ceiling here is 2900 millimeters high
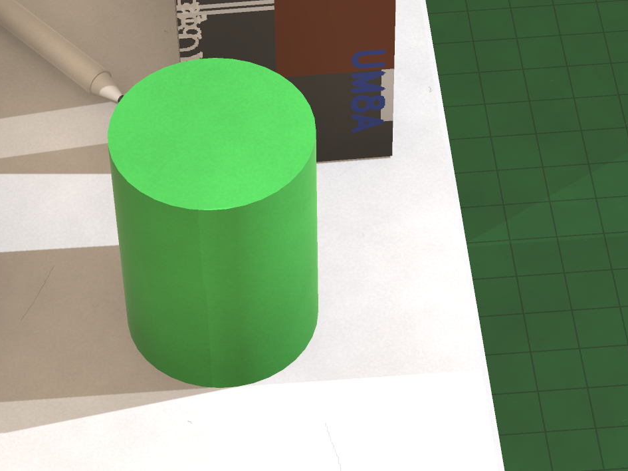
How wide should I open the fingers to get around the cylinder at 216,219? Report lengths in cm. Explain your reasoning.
Distance from the camera ≈ 62.7 cm
Opposite edges: (117, 224), (316, 221)
Size in the image = √((316 − 117)² + (224 − 221)²) = 199 px
Focal length ≈ 2340 px
Real size = distance from the camera × size in the image / focal length = 62.7 × 199 / 2340 = 5.3 cm
